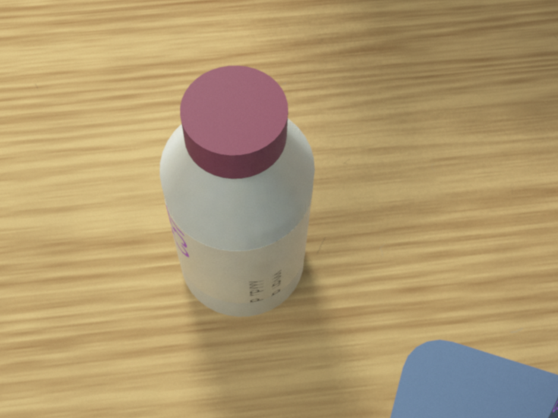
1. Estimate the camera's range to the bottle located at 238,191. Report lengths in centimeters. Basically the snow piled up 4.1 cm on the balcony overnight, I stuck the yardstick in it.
22 cm.
